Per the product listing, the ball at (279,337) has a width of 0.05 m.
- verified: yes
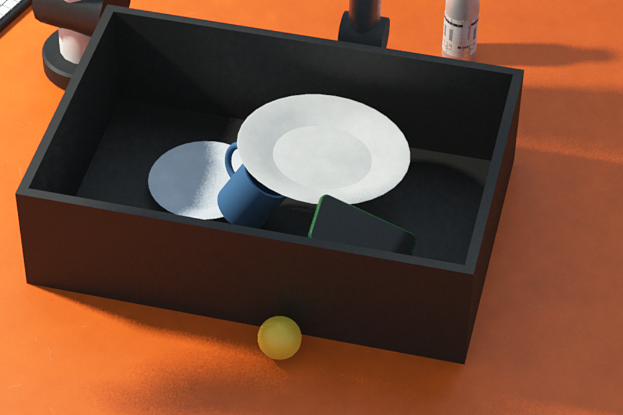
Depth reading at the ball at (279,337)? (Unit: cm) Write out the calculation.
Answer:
Real size ~ 5.0 cm (from the question)
Endpoints: (258, 338), (300, 338)
Size in the image = 300 - 258 = 42 px
Focal length ~ 2030 px
Depth = focal length * real size / size in the image = 2030 * 5.0 / 42 = 241.7 cm
